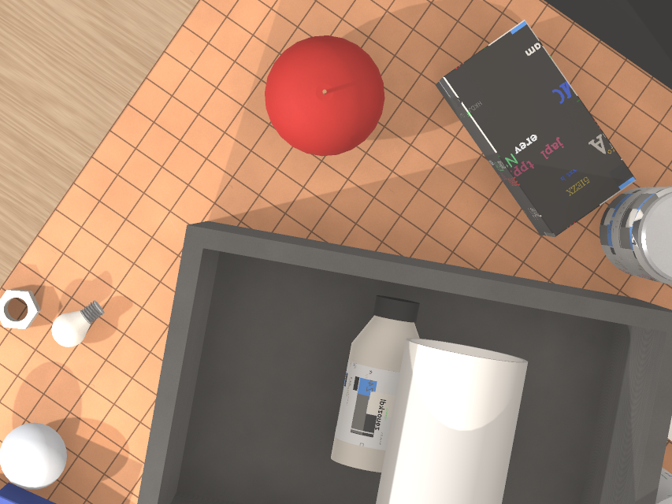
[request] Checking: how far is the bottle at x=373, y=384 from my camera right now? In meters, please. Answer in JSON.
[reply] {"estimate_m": 1.073}
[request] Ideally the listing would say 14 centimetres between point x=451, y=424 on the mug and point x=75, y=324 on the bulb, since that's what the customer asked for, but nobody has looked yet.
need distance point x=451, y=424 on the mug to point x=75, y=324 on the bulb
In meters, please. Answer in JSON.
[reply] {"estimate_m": 0.271}
